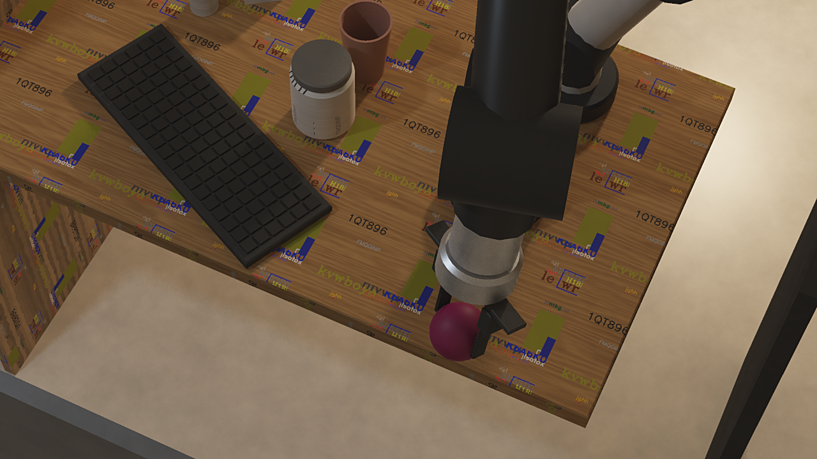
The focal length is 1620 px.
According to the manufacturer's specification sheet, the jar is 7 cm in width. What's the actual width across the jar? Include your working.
Real size = 7.0 cm (as stated)
There's nothing to calculate: the width is 7.0 cm.
